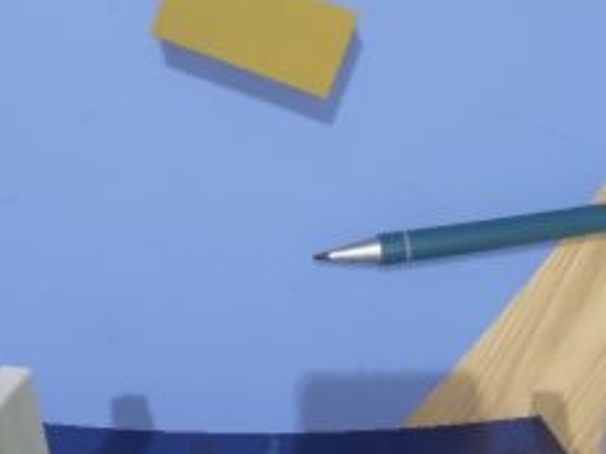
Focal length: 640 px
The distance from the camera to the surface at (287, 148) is 16 centimetres.
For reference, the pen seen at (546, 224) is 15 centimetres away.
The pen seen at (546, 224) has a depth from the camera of 15 centimetres.
